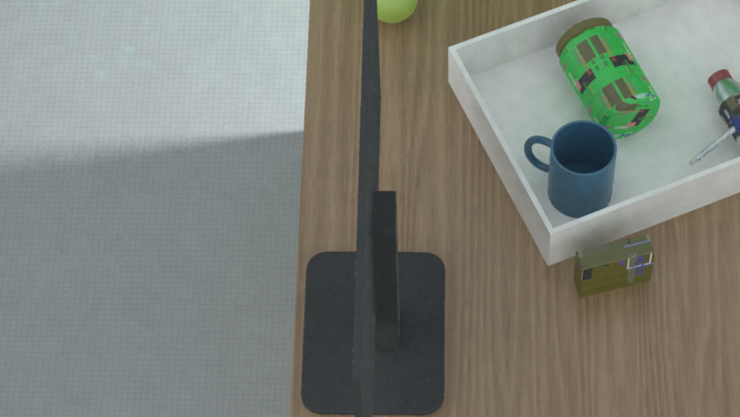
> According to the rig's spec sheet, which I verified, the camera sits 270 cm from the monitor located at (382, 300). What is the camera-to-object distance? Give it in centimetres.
270 cm
